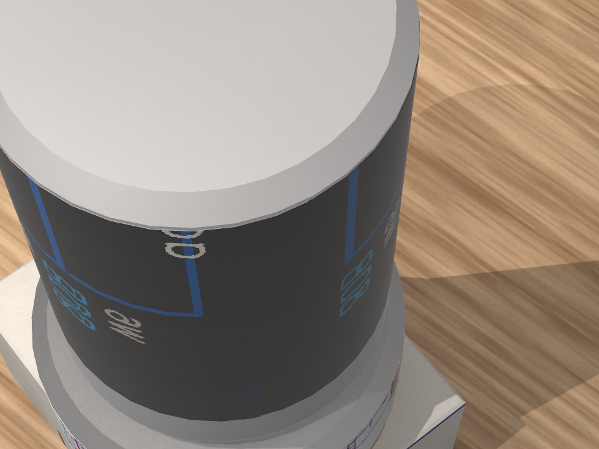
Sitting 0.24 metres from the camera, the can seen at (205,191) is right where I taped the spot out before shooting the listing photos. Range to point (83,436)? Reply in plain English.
The depth is 0.347 metres.
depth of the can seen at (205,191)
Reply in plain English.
0.24 metres from the camera.
